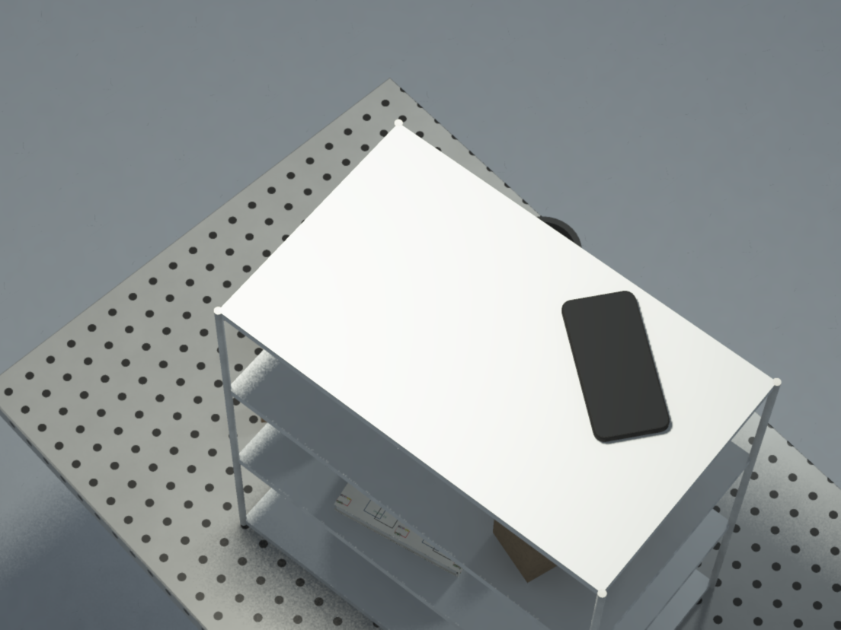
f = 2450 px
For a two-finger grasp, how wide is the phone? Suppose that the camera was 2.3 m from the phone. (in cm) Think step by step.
Depth = 230.0 cm (your figure)
Endpoints: (577, 375), (651, 356)
Apparent size = √((651 − 577)² + (375 − 356)²) = 76 px
True size = depth × apparent size ÷ focal length = 230.0 × 76 ÷ 2450 = 7.1 cm
